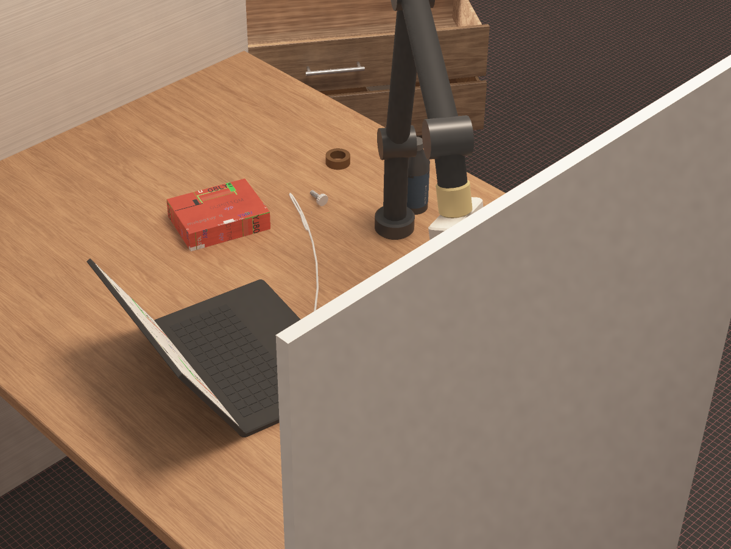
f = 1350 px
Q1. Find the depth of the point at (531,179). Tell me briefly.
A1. 5.6ft or so.

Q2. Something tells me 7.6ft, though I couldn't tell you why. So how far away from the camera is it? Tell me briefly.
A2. About 5.6ft.

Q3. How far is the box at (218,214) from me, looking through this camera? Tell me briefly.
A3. Roughly 8.3ft.

